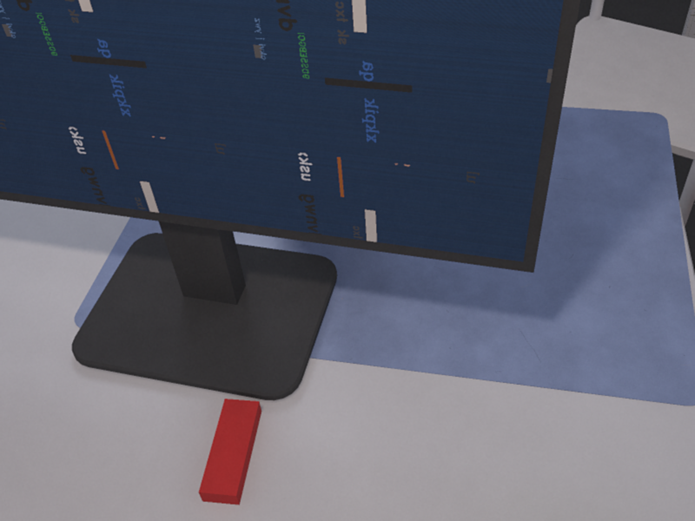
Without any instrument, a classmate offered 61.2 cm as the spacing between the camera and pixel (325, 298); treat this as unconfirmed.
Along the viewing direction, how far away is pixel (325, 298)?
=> Roughly 72 cm
